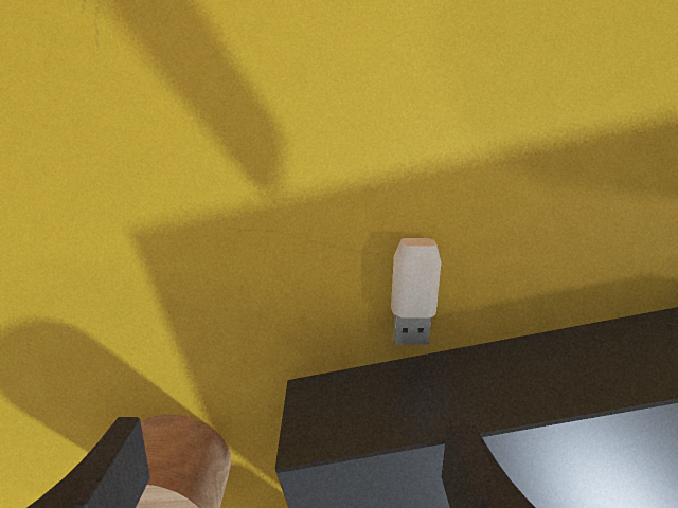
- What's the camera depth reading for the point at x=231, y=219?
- 139 mm
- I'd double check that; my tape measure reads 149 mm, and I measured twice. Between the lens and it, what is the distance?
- 149 mm
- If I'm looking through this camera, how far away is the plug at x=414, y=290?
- 148 mm
